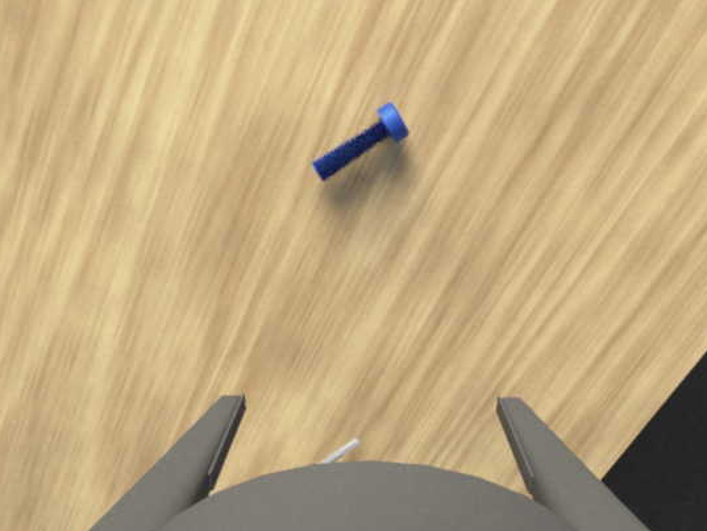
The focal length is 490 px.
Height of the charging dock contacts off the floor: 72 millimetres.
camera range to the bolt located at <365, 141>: 198 millimetres
